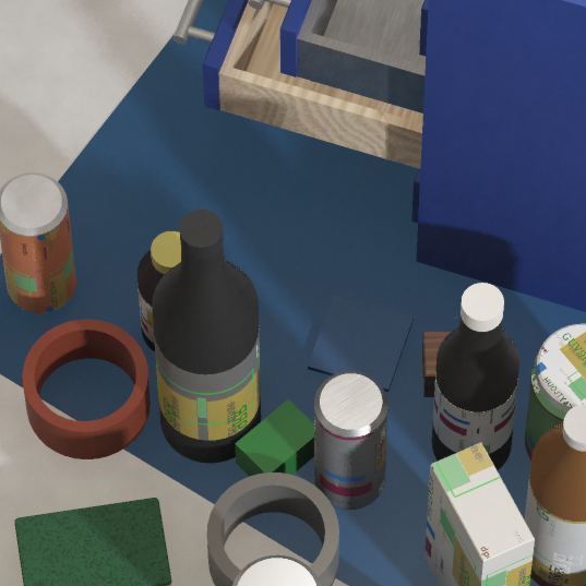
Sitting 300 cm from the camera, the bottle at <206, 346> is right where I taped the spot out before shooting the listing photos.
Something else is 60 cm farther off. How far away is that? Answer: 360 cm.
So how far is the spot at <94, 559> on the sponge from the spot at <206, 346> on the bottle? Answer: About 20 cm.
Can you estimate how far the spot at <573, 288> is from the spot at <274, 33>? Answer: About 30 cm.
